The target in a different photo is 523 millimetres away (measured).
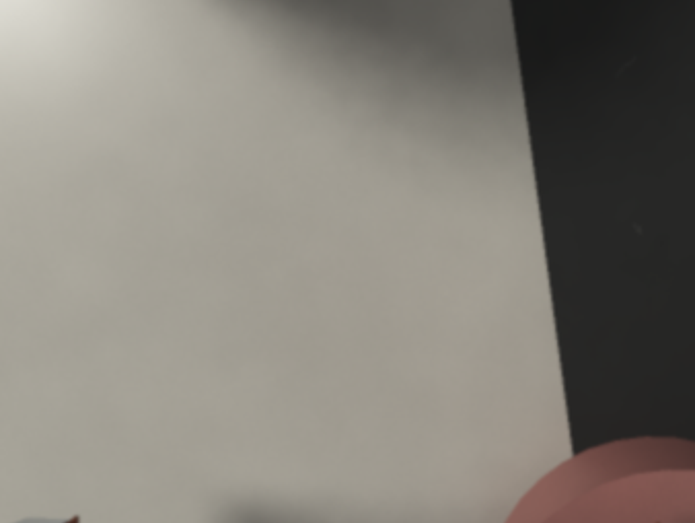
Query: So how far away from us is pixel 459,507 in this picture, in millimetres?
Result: 167 millimetres
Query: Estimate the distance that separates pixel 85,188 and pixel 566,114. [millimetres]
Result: 99 millimetres
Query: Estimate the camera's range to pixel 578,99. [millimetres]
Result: 154 millimetres
